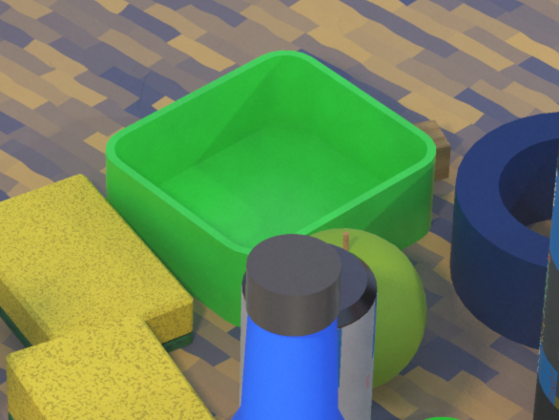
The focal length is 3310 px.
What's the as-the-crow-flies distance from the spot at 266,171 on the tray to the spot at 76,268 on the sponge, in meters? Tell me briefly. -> Estimated: 0.13 m.
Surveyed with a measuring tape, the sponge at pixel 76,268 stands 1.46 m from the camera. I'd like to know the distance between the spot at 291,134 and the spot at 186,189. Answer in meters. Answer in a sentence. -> It comes to 0.07 m.
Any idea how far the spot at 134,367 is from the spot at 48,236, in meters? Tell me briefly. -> 0.11 m
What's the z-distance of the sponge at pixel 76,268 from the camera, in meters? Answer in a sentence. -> That's 1.46 m.
